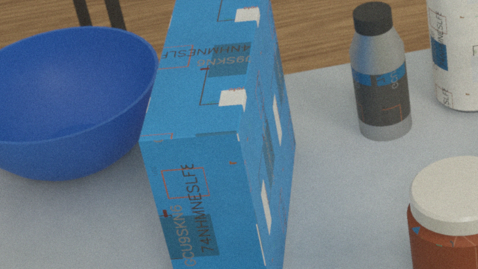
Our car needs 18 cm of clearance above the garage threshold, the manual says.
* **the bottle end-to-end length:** 11.3 cm
